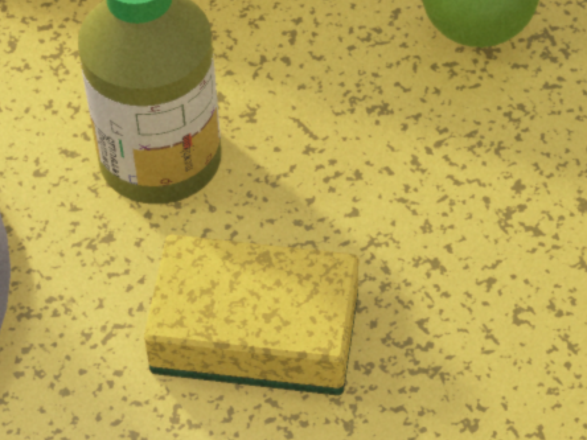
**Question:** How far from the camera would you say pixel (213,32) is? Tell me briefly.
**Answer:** 95 centimeters from the camera.

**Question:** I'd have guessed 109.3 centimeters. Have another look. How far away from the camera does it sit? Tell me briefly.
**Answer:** The camera is 95 centimeters from pixel (213,32).

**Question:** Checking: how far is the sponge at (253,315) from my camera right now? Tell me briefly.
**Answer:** Depth: 80.6 centimeters.

